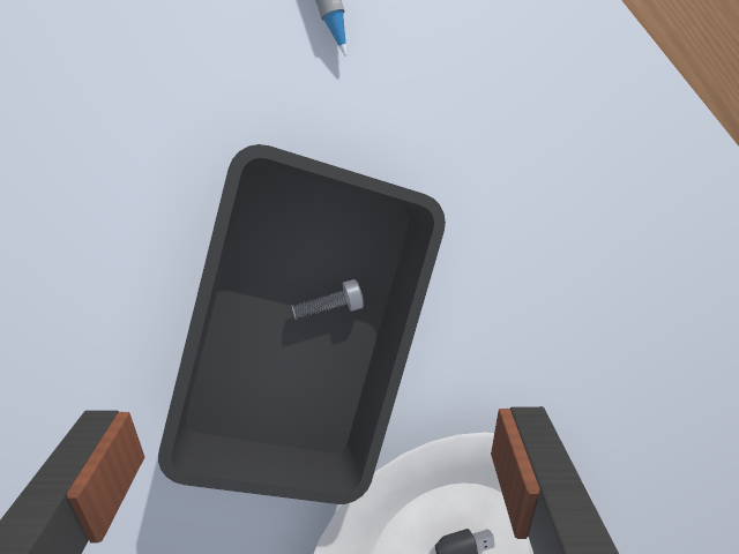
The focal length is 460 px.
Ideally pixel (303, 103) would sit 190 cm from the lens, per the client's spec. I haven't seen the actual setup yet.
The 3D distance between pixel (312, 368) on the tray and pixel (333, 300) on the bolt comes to 4.1 cm.
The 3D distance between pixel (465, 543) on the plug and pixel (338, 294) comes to 16.4 cm.
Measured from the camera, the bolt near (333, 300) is 23.2 cm away.
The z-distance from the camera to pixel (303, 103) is 22.8 cm.
